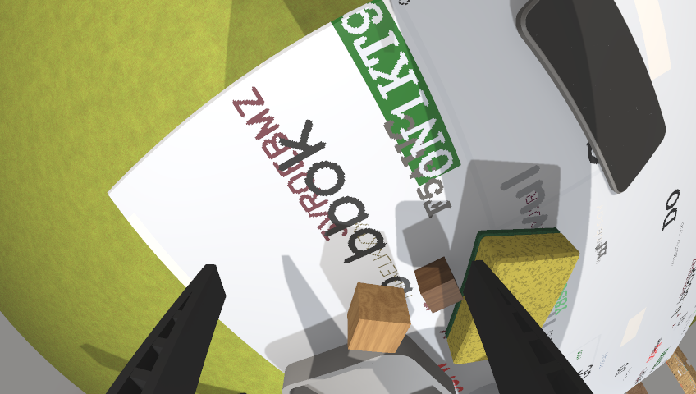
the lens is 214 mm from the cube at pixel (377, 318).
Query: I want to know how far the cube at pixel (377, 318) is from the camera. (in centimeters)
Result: 21.4 cm.
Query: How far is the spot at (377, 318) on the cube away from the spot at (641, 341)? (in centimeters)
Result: Approximately 65.7 cm.
